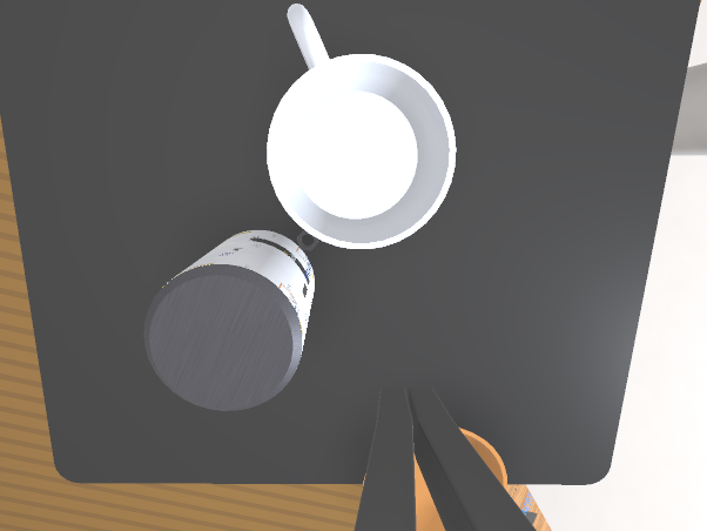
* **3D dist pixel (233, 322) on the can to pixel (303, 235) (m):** 0.115
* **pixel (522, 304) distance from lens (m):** 0.324
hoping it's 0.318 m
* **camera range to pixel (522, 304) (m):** 0.324
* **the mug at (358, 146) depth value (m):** 0.292
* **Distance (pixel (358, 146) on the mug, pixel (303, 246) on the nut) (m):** 0.075
